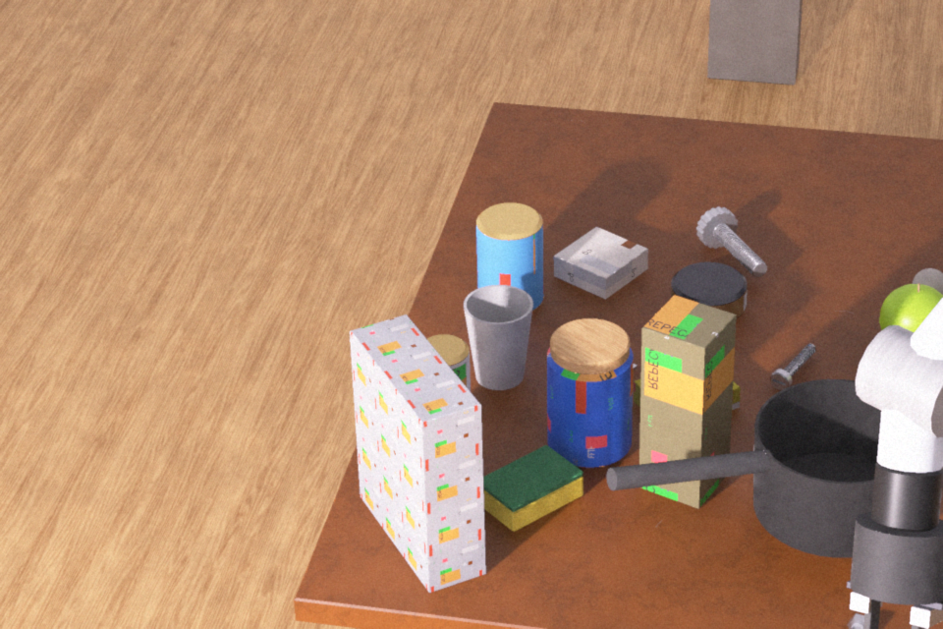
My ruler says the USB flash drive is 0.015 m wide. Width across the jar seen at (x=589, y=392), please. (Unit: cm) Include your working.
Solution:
Distance from the camera ≈ 248.1 cm
Opposite edges: (547, 393), (632, 393)
Size in pixels = 632 - 547 = 85 px
Focal length ≈ 2440 px
Actual size = distance from the camera × size in pixels / focal length = 248.1 × 85 / 2440 = 8.6 cm
